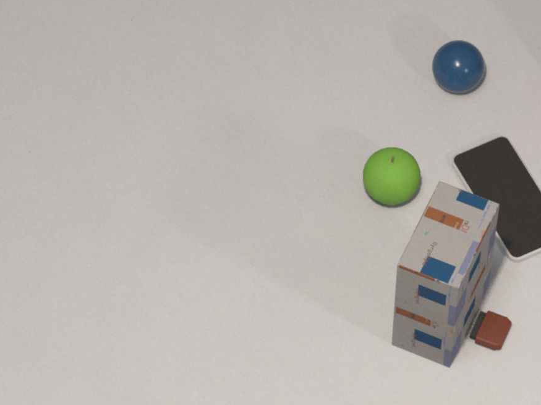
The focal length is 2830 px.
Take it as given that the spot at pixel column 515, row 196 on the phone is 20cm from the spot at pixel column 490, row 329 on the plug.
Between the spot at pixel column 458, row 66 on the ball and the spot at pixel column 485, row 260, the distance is 32cm.
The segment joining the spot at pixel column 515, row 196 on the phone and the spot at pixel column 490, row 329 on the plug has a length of 20cm.
